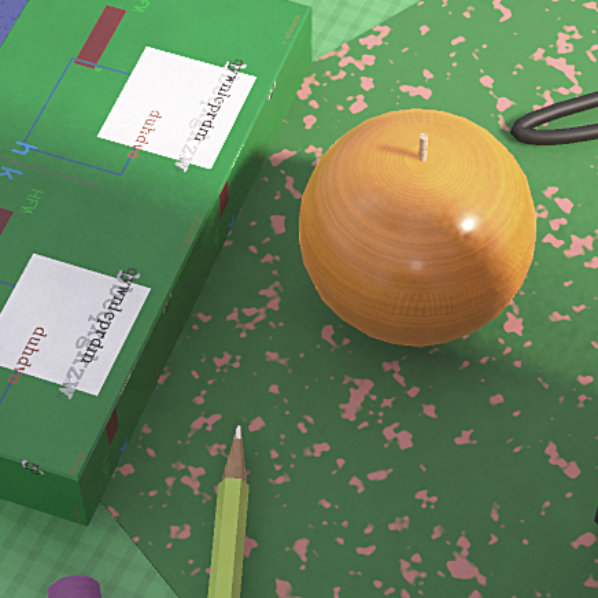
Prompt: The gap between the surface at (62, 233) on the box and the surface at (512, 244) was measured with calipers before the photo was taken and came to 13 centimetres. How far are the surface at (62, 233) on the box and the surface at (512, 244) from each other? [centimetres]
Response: 13 centimetres.

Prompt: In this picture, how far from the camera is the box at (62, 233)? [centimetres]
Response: 56.8 centimetres.

